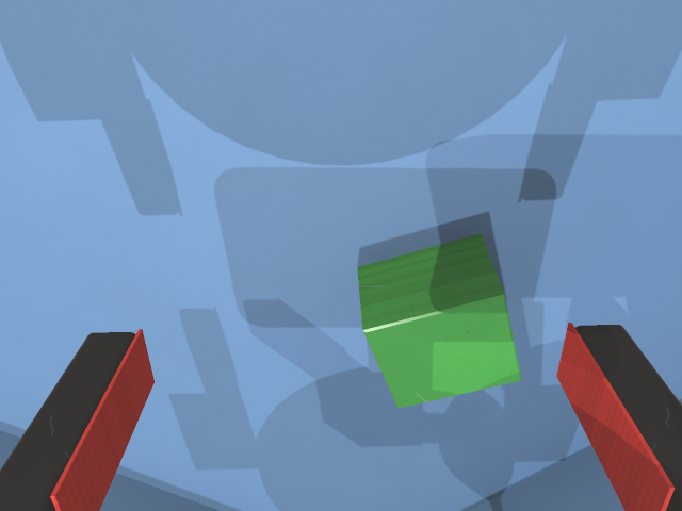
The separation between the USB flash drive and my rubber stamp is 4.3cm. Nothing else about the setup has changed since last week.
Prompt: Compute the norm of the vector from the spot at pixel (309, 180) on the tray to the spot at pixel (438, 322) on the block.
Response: about 4.1cm

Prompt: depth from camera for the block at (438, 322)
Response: about 11.8cm

